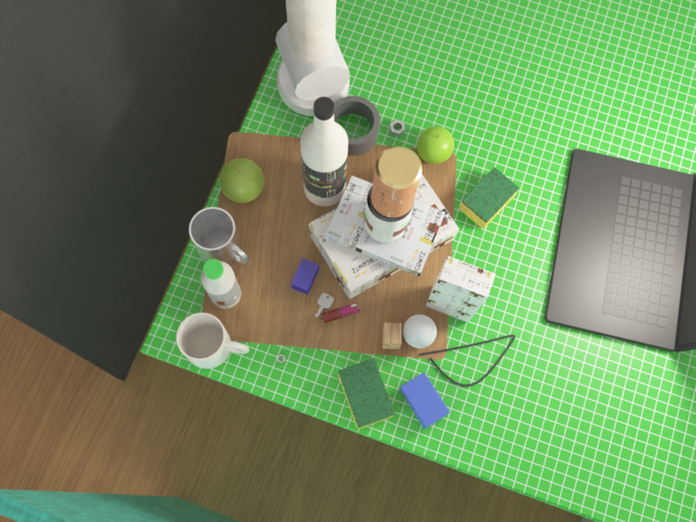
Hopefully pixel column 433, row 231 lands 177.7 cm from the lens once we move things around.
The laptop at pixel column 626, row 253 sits 137 cm from the camera.
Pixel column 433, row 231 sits 130.9 cm from the camera.
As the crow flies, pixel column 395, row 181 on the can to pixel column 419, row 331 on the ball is 30.2 cm.
